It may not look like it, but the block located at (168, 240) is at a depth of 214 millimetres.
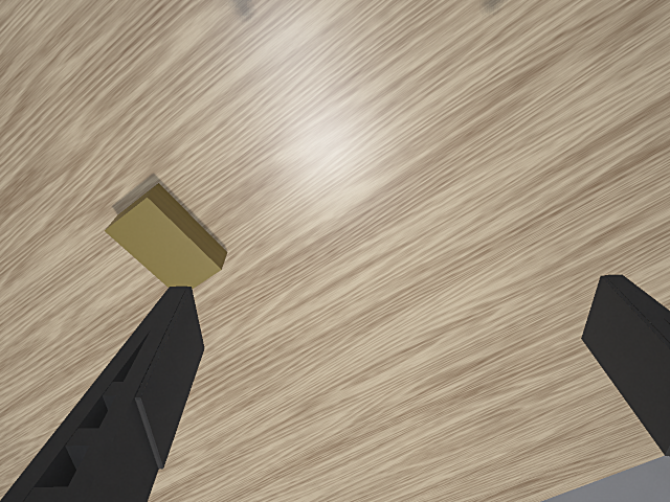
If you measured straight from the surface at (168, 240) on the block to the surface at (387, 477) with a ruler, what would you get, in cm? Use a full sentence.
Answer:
Taking depth into account, the surface at (168, 240) on the block and the surface at (387, 477) are 24 cm apart.
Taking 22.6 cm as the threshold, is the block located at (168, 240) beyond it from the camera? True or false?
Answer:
false
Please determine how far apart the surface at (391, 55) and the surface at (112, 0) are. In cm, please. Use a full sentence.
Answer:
From the surface at (391, 55) to the surface at (112, 0) it is 11 cm.
